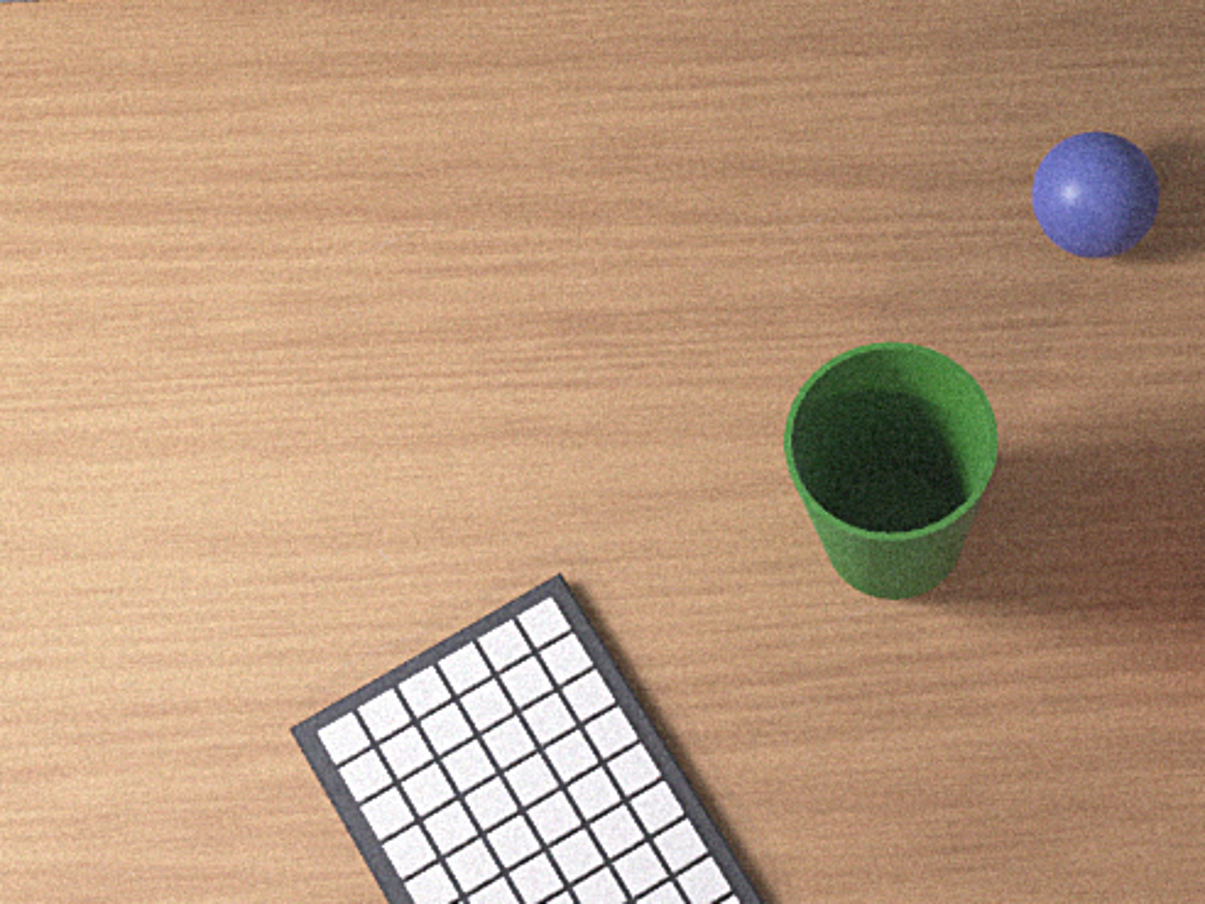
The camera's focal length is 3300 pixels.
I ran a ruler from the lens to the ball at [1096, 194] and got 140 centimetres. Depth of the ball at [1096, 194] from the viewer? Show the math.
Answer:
Depth ≈ 140.0 cm (your figure)
So the depth is 140.0 cm.
